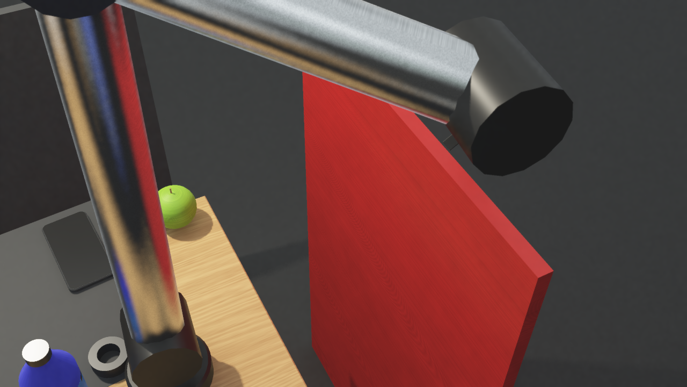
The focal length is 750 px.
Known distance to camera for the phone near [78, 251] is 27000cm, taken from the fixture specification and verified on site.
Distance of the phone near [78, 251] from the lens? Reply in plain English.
That 27000cm doesn't fit this picture. I'd estimate 119.3cm.

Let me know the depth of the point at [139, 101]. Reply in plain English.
The camera is 70cm from the point at [139, 101].

